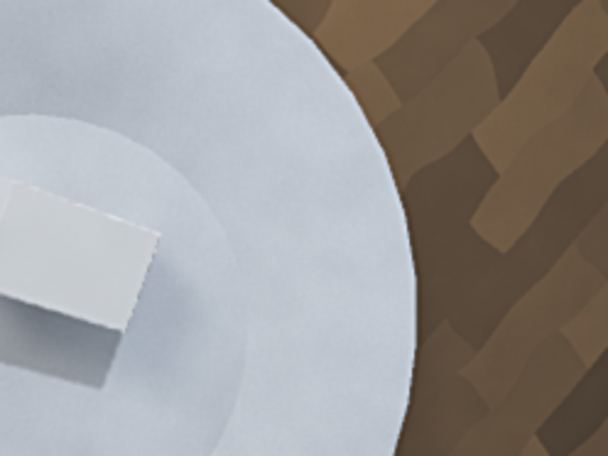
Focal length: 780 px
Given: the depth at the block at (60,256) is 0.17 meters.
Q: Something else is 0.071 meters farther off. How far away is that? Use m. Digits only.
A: 0.241
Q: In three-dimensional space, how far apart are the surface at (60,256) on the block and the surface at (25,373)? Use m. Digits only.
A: 0.043
